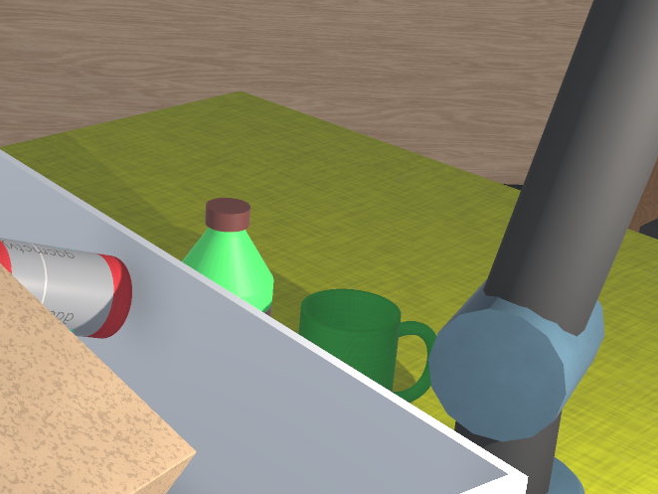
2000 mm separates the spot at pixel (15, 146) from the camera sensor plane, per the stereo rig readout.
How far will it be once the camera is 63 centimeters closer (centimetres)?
137 centimeters
